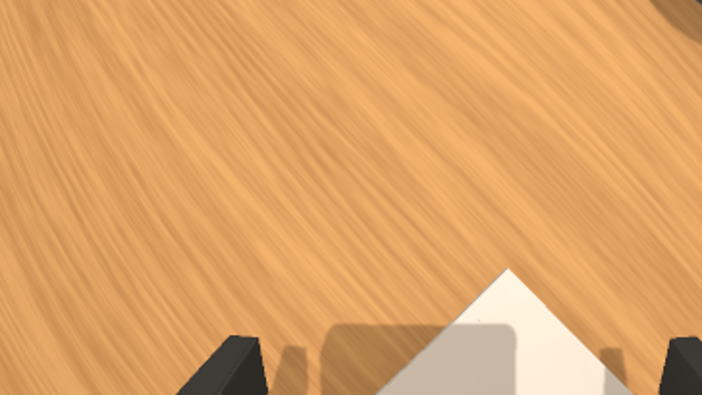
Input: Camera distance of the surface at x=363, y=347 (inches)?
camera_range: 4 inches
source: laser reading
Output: 4
